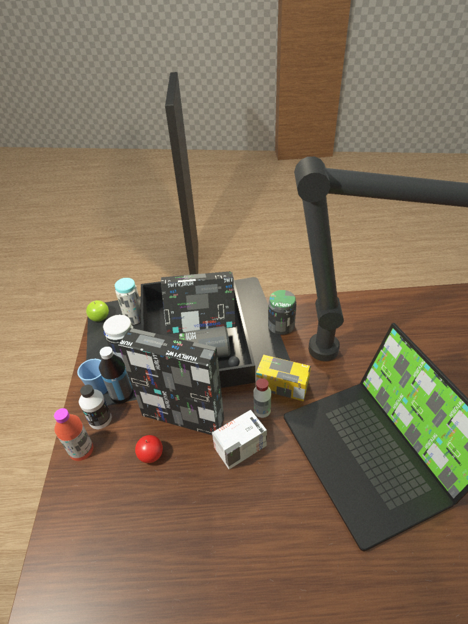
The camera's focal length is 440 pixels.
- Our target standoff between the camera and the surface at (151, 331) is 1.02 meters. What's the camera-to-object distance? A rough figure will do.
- 1.37 meters
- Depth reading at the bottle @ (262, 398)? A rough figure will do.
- 1.08 meters
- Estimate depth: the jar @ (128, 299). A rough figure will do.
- 1.32 meters
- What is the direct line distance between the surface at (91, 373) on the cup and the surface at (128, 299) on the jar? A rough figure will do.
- 0.24 meters
